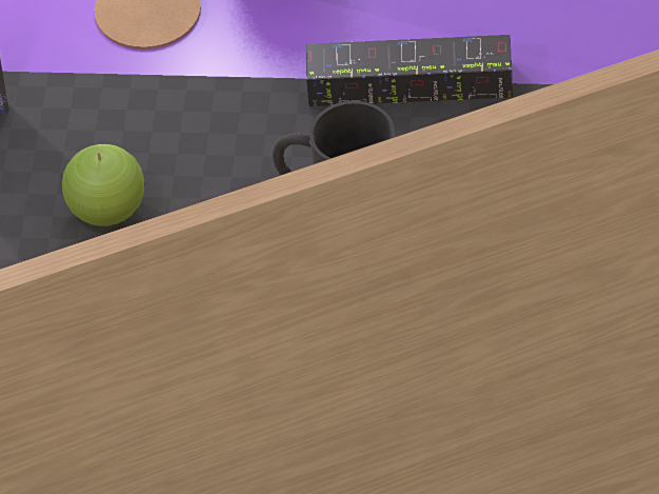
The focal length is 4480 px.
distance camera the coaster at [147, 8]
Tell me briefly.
It's roughly 4.15 m from the lens.
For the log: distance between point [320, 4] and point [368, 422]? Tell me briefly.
Approximately 0.66 m.
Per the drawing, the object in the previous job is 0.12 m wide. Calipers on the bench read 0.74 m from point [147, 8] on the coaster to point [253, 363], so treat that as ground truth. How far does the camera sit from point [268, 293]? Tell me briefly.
3.45 m.
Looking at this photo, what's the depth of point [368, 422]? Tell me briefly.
It's 3.62 m away.
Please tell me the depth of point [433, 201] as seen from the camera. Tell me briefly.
The camera is 3.45 m from point [433, 201].
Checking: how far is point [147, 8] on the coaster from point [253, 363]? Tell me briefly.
0.74 m, as you mentioned.
